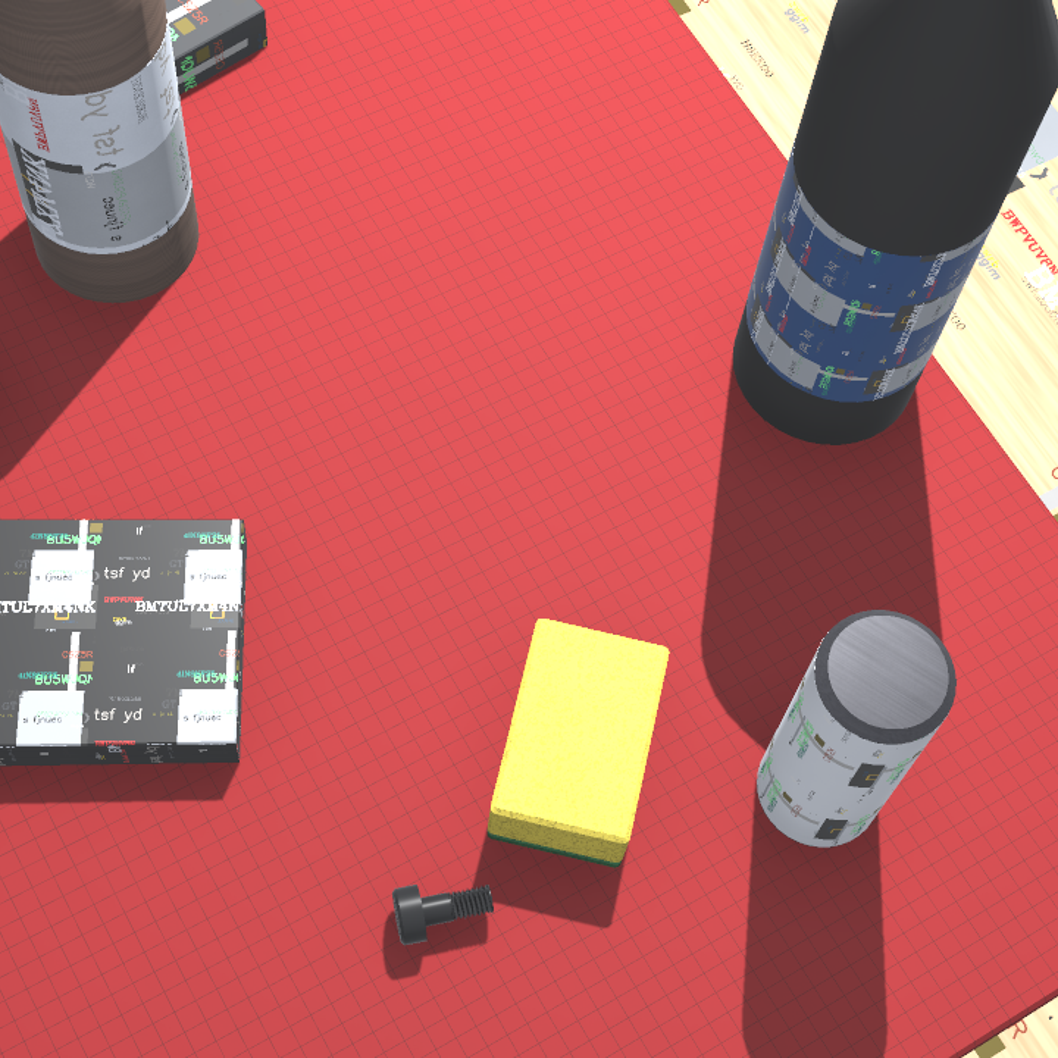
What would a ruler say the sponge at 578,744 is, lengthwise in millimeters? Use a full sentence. The overall length of the sponge at 578,744 works out to 93 millimeters.
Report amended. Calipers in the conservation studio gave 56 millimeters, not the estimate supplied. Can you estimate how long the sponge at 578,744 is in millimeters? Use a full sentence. Along its longest axis, the sponge at 578,744 measures 56 millimeters.
